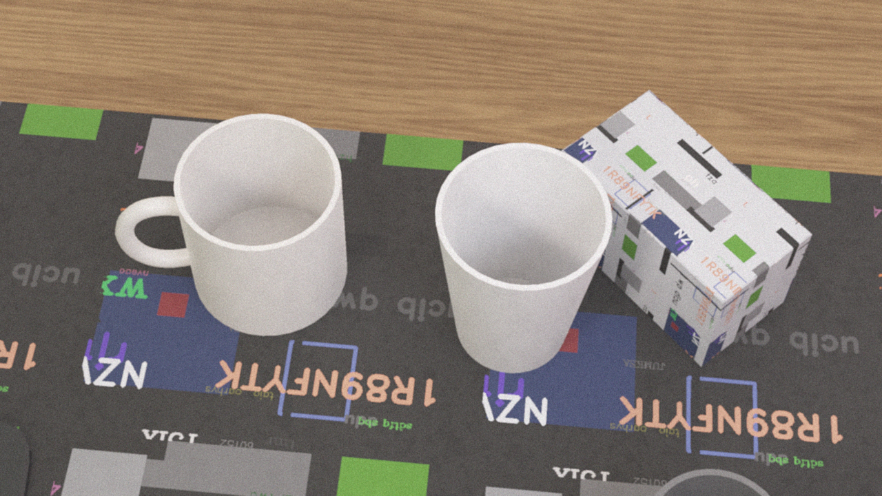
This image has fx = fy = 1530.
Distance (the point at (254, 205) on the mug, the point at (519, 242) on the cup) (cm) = 16.2
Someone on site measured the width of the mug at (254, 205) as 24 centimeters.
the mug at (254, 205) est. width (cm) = 24
